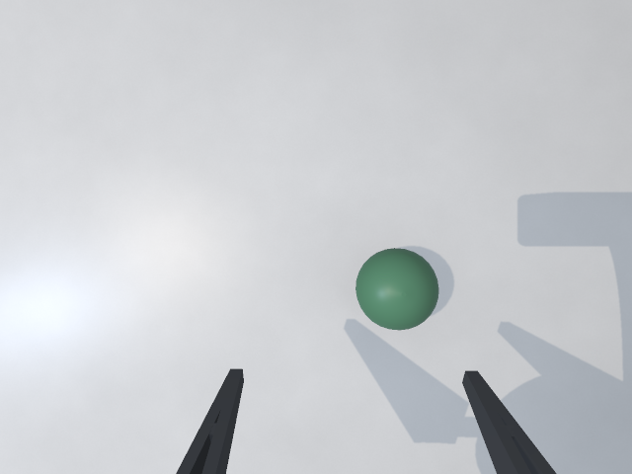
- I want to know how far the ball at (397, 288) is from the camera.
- 0.164 m.
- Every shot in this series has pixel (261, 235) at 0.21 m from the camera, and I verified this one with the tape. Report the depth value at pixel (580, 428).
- 0.201 m.
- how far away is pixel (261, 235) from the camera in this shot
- 0.21 m.
